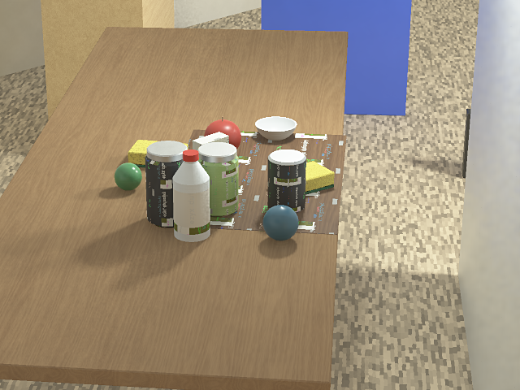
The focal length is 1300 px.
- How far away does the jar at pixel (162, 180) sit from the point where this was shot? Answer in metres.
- about 2.45 m
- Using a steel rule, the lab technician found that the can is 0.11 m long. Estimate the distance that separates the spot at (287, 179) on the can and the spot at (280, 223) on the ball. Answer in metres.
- about 0.14 m
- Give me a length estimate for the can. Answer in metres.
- 0.11 m
